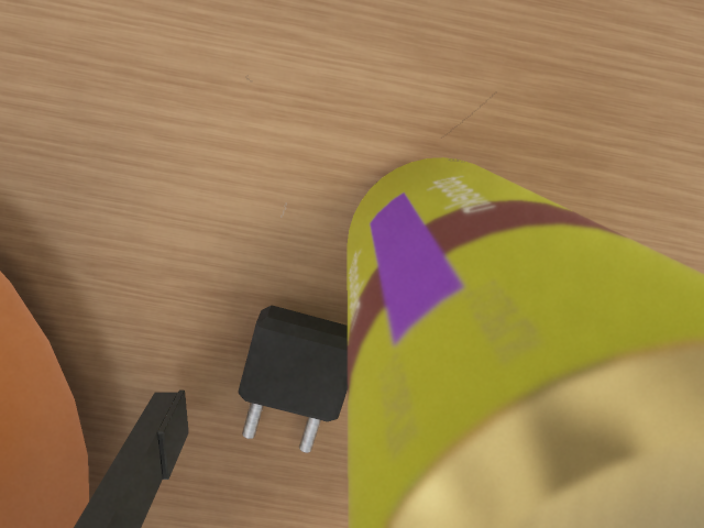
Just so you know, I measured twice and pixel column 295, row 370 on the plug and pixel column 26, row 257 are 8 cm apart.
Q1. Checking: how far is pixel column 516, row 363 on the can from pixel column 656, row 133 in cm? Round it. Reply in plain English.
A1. In the real scene, pixel column 516, row 363 on the can and pixel column 656, row 133 are separated by 13 cm, point to point.

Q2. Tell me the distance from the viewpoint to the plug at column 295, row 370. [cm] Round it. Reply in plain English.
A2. The plug at column 295, row 370 is at a depth of 15 cm.

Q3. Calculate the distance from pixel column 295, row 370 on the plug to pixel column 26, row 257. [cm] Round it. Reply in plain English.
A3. Pixel column 295, row 370 on the plug and pixel column 26, row 257 are 8 cm apart.

